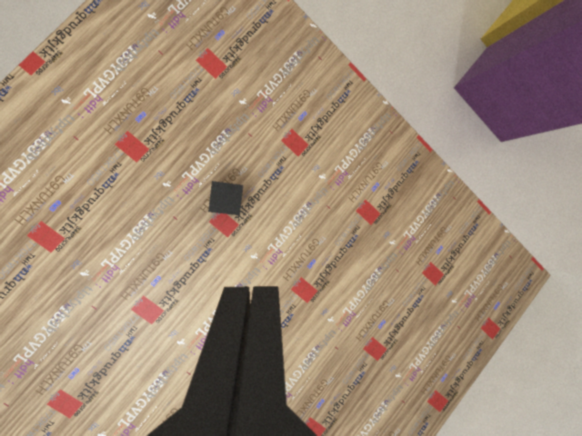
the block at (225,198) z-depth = 37.6 cm.
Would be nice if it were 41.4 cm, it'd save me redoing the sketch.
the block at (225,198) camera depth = 37.6 cm.
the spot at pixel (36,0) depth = 115 cm.
